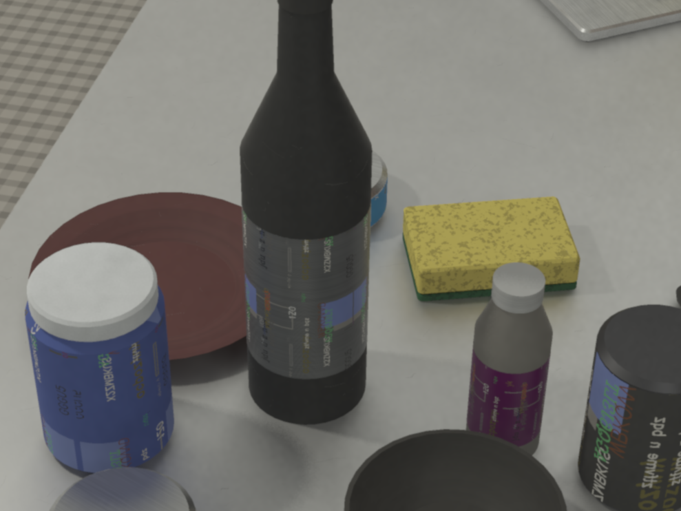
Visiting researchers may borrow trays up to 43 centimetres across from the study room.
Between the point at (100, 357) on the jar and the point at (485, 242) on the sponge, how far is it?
Roughly 31.4 centimetres in a straight line.
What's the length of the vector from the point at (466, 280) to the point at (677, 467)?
Around 22.6 centimetres.
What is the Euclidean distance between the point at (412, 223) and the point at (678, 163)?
About 24 centimetres.
